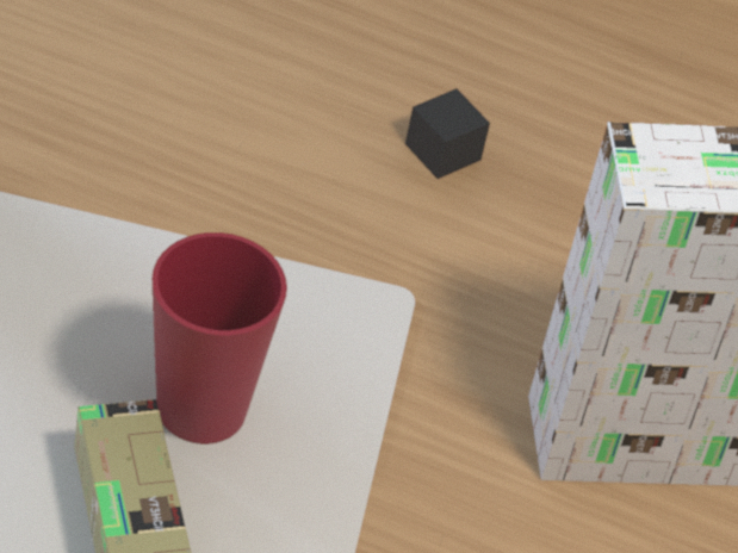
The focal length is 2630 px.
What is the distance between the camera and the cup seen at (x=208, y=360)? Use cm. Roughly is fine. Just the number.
132
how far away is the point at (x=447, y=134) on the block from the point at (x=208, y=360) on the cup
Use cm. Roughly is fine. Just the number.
27
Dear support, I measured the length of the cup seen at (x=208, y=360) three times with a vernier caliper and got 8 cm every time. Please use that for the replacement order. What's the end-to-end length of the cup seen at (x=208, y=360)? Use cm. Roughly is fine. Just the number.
8
